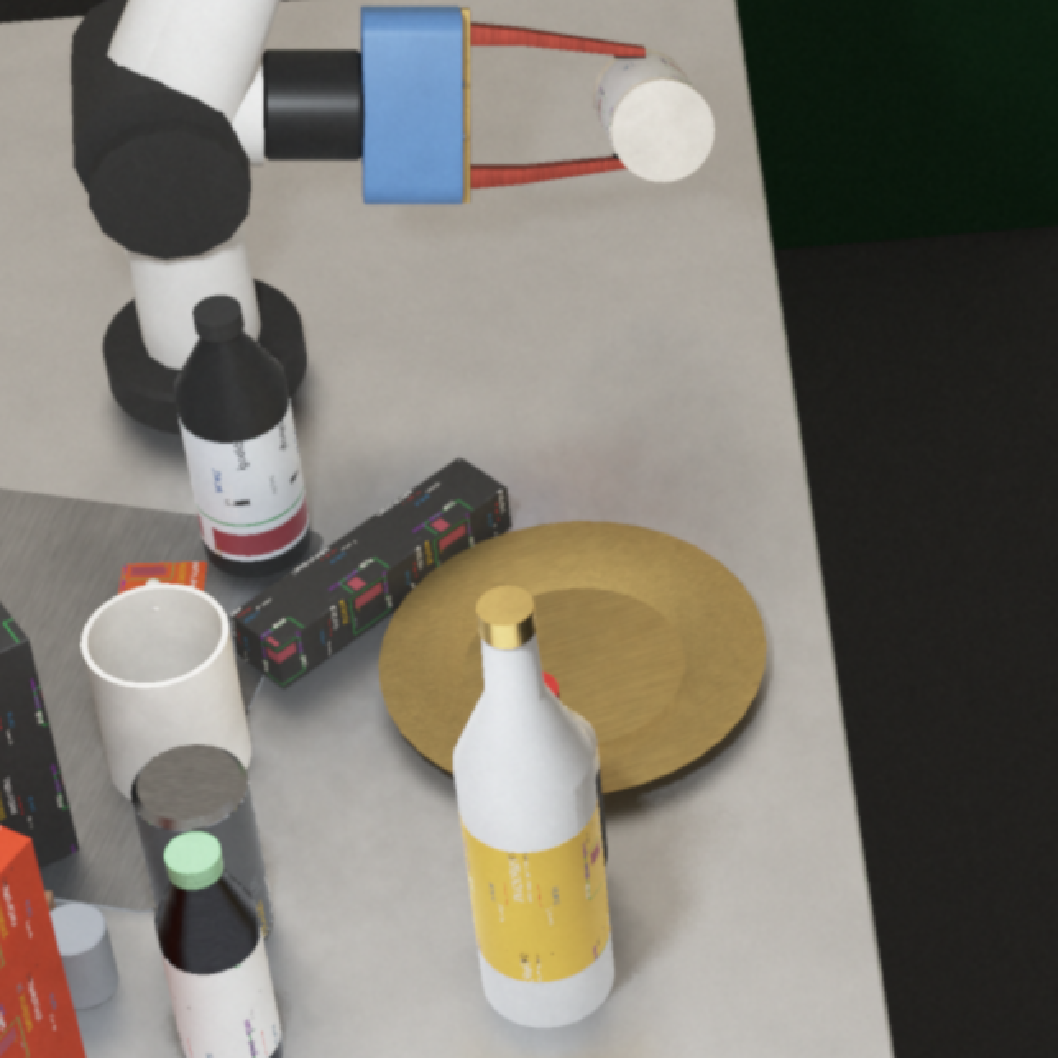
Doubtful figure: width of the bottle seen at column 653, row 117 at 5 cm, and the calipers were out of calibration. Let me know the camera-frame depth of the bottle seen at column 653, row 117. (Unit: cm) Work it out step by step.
True span ~ 6.2 cm
Opposite edges: (610, 138), (696, 90)
Apparent span = sqrt((696 - 610)**2 + (138 - 90)**2) = 98 px
Focal length ~ 3850 px
Depth = focal length * true span / apparent span = 3850 * 6.2 / 98 = 243.6 cm
